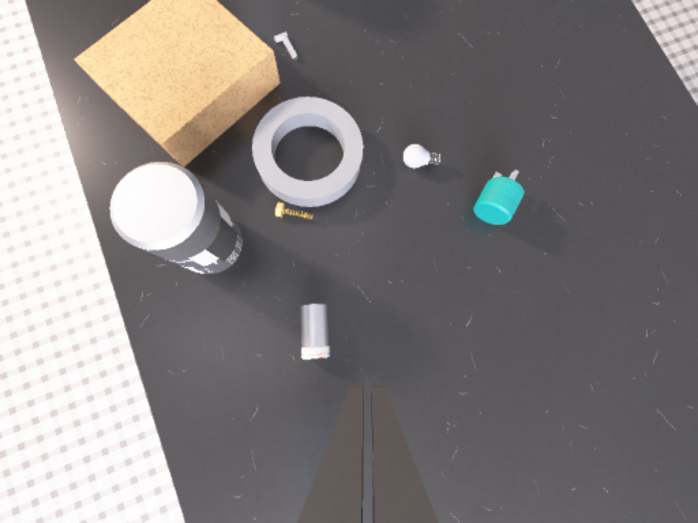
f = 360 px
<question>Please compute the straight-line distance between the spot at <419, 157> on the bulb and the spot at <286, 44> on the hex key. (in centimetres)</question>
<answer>They're about 20.4 cm apart.</answer>
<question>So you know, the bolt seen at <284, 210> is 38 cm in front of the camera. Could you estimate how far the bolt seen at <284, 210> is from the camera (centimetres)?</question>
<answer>It's 38 cm.</answer>
